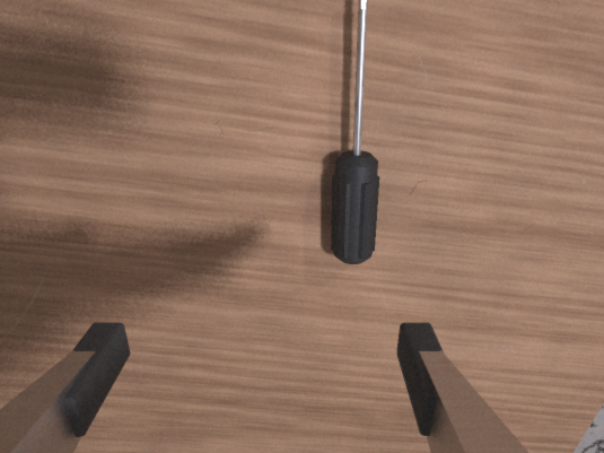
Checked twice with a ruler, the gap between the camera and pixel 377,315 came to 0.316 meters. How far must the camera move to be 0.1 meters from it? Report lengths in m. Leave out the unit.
0.216

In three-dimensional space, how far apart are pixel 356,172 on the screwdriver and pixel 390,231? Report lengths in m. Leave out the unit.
0.064

